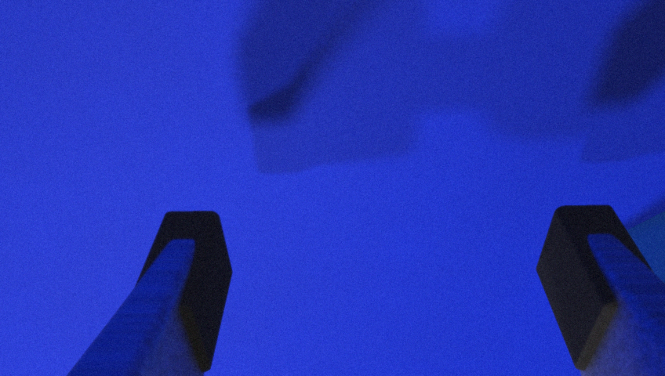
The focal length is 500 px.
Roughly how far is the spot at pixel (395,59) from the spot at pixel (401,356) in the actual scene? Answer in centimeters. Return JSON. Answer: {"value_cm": 10.9}
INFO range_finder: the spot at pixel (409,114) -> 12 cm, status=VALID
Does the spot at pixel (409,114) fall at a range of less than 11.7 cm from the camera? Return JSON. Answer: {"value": false}
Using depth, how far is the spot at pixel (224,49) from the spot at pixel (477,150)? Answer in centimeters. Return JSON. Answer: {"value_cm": 6.6}
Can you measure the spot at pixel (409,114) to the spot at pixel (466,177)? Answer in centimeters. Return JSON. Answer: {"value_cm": 2.5}
